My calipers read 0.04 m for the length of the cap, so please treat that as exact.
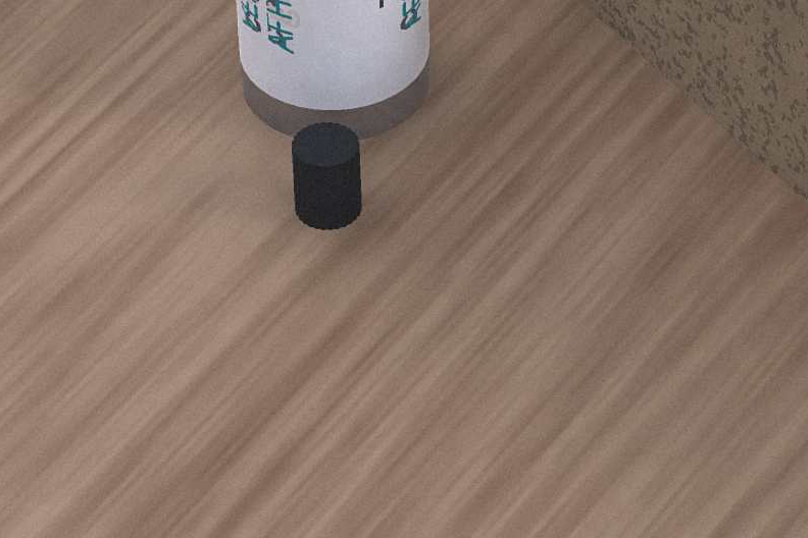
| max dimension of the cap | 0.04 m |
